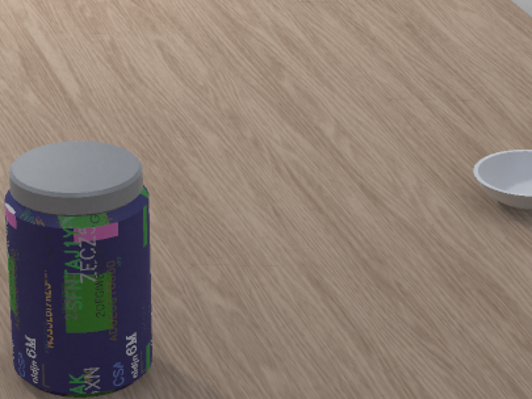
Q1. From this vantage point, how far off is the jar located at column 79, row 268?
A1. 1.35 metres

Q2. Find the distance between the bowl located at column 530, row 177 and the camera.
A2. 1.65 metres

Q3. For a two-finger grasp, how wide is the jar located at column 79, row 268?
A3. 0.08 metres

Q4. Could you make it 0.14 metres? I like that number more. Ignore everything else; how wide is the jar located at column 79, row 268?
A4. 0.08 metres

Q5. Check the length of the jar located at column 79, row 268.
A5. 0.15 metres

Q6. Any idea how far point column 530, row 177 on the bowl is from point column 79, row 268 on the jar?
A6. 0.44 metres

